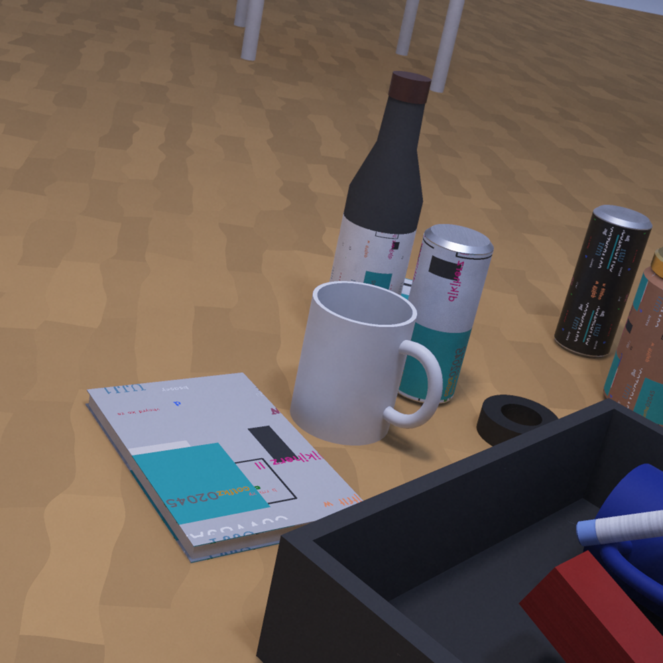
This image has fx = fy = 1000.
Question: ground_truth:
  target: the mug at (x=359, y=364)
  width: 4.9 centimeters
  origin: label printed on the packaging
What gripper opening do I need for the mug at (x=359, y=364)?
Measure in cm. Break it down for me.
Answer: Actual size ≈ 4.9 cm (given)
There's nothing to calculate: the width is 4.9 cm.
